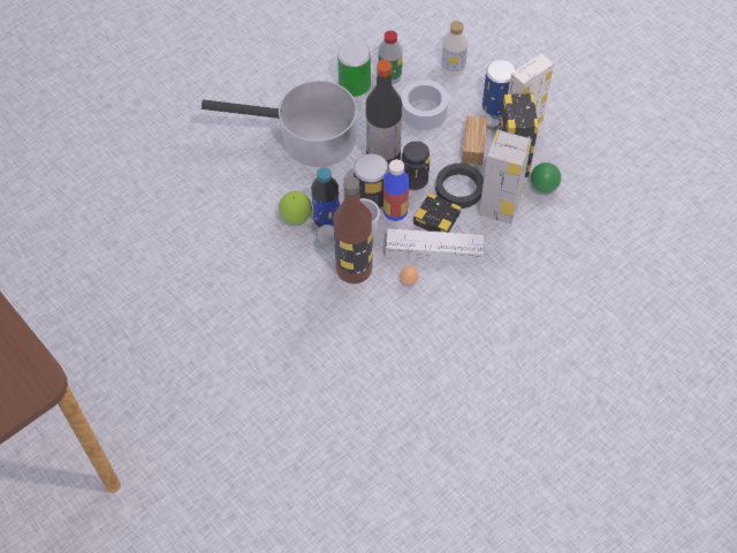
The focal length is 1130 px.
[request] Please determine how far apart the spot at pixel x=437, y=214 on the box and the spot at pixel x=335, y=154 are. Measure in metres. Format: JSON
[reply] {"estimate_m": 0.27}
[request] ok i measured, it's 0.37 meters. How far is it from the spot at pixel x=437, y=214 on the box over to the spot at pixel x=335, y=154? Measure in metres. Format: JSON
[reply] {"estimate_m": 0.37}
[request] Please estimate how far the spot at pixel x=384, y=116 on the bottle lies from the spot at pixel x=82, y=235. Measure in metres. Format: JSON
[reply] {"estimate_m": 0.95}
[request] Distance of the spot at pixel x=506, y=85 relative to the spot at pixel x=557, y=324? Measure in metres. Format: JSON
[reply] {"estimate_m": 0.76}
